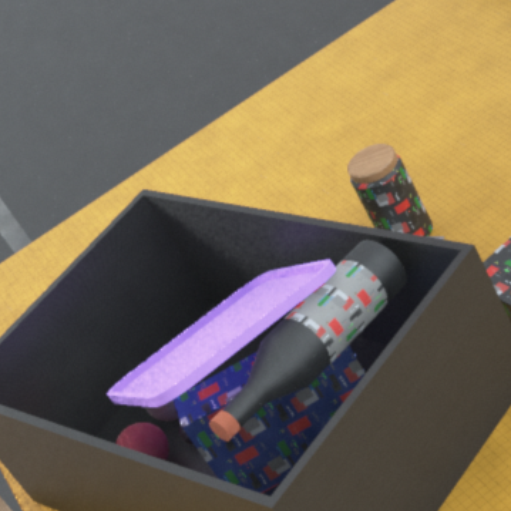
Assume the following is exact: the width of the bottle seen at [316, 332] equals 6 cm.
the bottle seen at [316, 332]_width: 6 cm
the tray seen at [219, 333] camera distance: 153 cm
